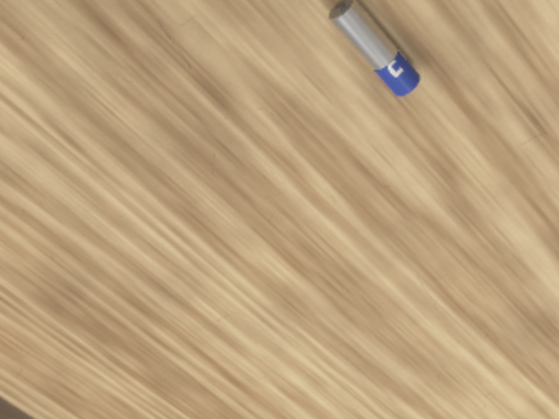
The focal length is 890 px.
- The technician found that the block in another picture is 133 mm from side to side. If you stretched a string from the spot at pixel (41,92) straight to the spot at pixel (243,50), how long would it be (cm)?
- Approx. 9.9cm.
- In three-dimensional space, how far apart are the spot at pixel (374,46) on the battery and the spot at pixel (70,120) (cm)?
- Approx. 15.2cm.
